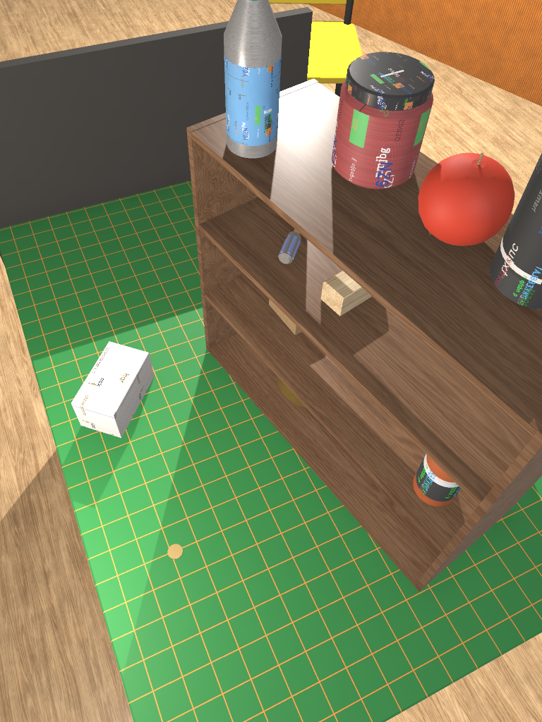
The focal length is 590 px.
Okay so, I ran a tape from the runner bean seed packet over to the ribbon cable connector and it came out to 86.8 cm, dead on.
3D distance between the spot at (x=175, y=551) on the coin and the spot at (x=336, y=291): 40.4 cm
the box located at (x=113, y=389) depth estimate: 85.6 cm
